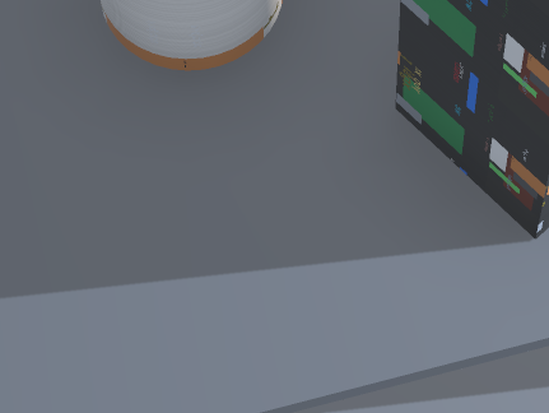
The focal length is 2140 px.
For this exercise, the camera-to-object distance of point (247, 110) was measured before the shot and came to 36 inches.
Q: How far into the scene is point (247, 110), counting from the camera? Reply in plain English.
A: Depth: 36 inches.
